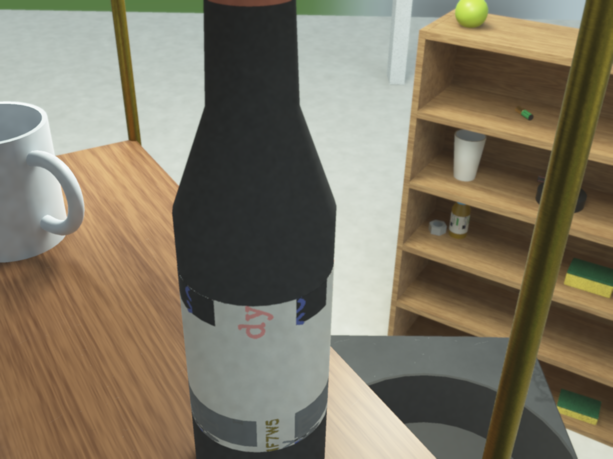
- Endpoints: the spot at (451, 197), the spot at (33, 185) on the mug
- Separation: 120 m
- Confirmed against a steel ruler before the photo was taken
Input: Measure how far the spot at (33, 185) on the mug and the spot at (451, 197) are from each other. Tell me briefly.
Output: That 120 m doesn't fit this picture. I'd estimate 123.9 centimeters.
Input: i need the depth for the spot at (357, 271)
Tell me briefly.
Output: Its depth is about 224.1 centimeters.
